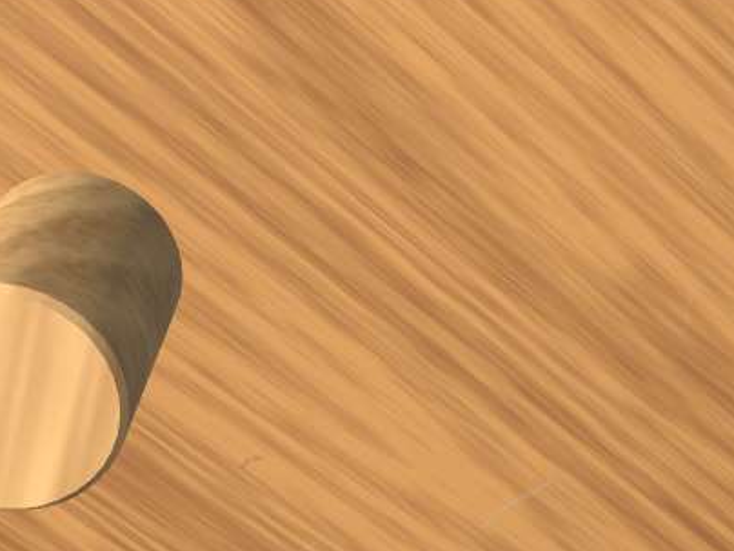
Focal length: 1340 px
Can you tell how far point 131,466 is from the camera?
9.2 inches
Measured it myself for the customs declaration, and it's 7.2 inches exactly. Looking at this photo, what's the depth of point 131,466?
7.2 inches
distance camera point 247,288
6.8 inches
